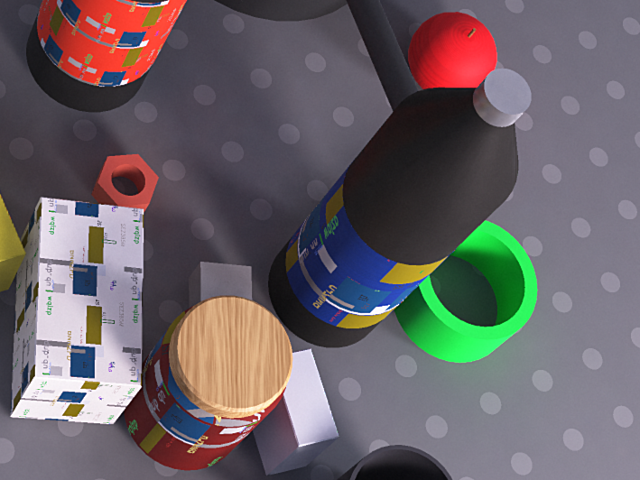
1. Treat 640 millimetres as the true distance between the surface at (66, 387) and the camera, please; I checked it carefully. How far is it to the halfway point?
320 millimetres
